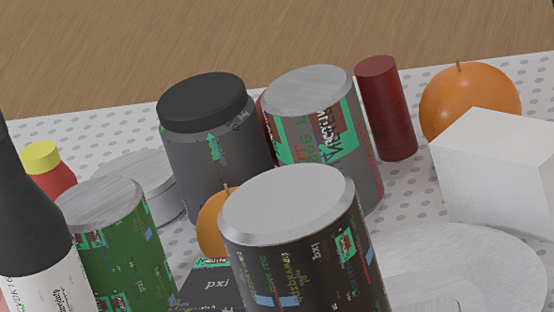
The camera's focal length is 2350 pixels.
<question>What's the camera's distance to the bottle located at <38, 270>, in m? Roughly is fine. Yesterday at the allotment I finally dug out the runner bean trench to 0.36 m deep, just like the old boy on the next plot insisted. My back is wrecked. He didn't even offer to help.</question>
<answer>1.7 m from the camera.</answer>
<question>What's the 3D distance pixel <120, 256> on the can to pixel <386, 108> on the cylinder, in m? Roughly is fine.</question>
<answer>They're about 0.3 m apart.</answer>
